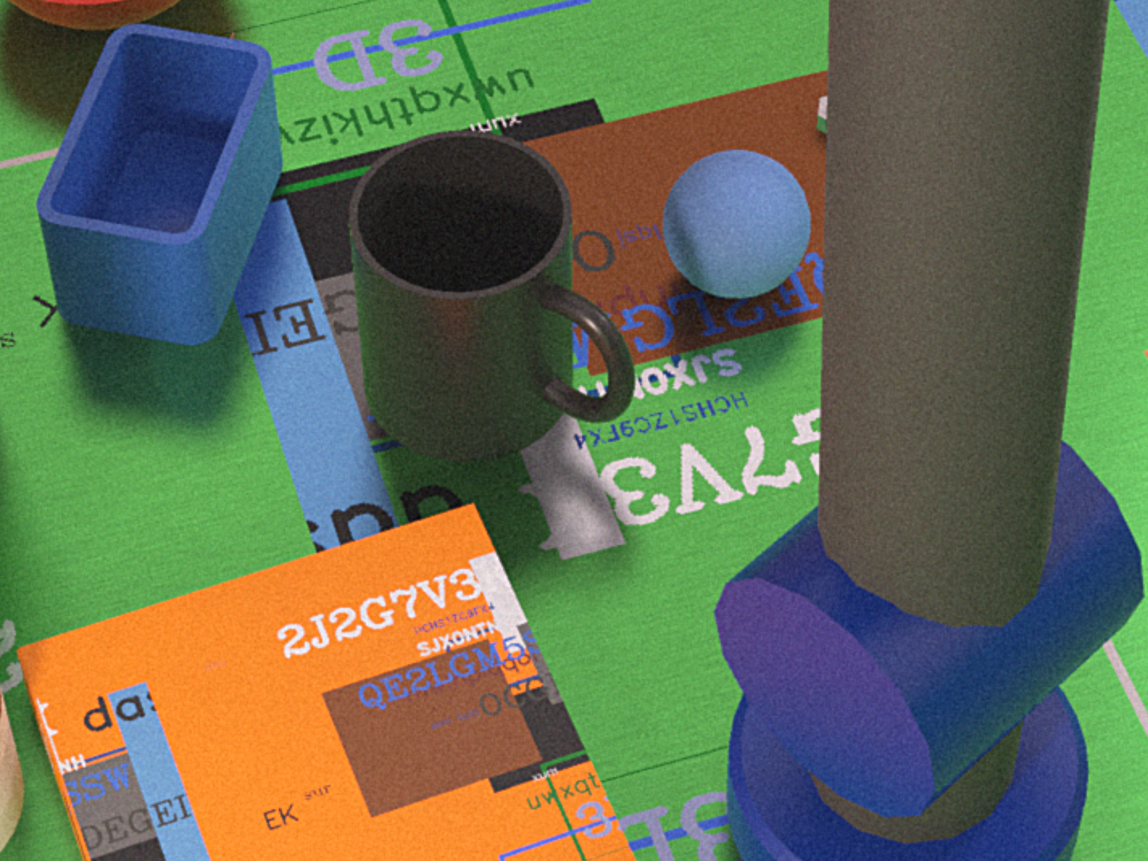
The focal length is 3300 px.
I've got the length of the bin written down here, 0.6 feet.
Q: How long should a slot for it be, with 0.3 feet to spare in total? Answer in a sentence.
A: That comes to 0.9 feet.
